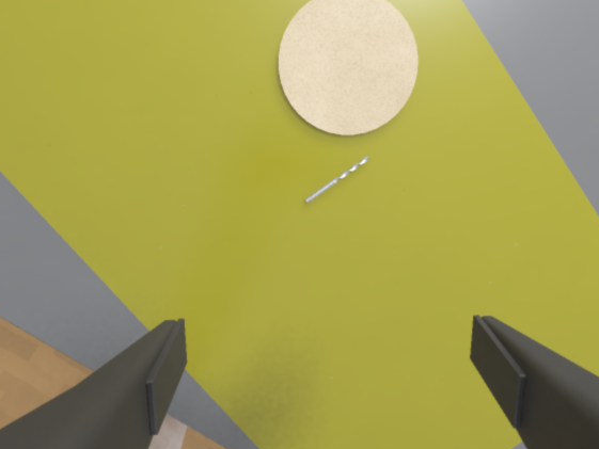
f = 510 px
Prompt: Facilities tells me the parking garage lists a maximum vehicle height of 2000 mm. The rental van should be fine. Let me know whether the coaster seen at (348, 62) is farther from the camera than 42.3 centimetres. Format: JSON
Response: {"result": false}

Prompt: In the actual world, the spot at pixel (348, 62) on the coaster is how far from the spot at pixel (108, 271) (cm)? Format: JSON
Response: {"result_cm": 24.1}

